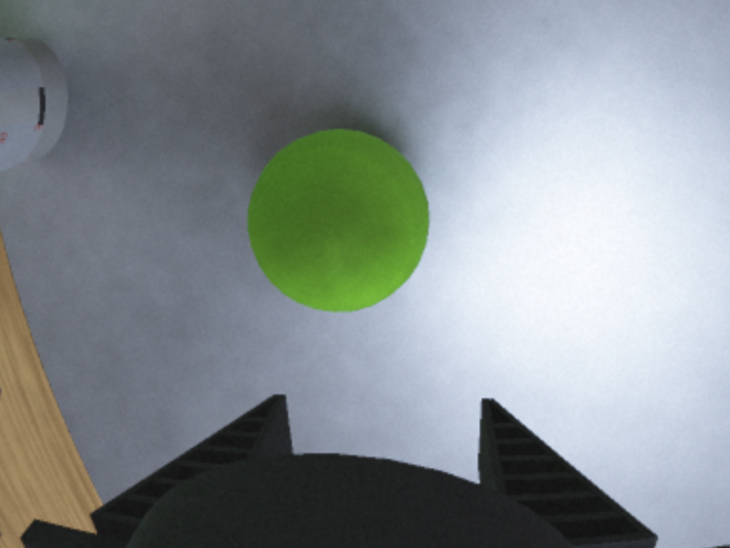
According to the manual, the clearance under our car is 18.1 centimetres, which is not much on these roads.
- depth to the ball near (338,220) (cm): 14.7
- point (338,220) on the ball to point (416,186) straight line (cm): 2.8
